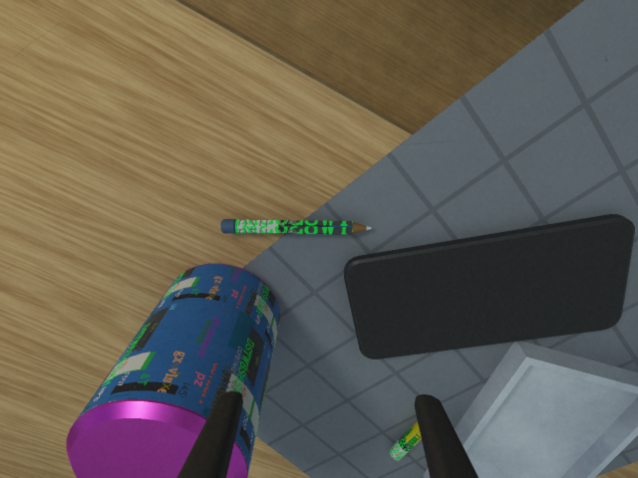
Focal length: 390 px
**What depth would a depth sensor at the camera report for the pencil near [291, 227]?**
around 8.5 inches

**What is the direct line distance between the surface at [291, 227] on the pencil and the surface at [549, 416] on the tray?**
around 9.3 inches

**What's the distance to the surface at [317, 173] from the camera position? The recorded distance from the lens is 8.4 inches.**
8.4 inches

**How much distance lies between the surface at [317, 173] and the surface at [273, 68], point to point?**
around 2.3 inches

